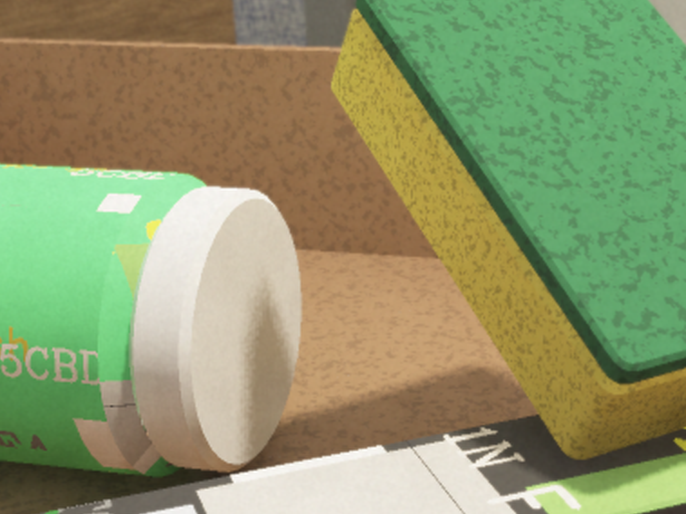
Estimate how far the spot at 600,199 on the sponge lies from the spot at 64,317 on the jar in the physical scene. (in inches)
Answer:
roughly 4.9 in
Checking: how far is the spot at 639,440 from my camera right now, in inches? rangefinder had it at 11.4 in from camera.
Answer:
11.4 in
